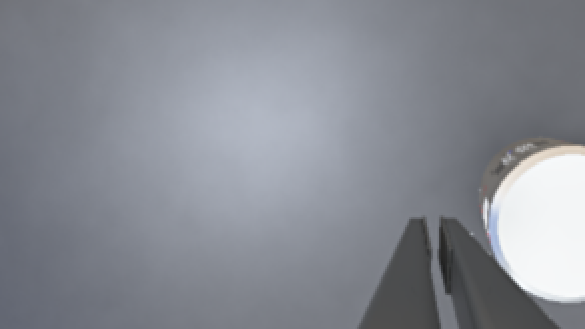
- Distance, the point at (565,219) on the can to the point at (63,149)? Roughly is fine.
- Approx. 36 cm
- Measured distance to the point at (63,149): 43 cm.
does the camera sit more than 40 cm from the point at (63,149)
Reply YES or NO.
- YES
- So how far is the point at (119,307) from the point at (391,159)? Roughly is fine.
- Approx. 24 cm
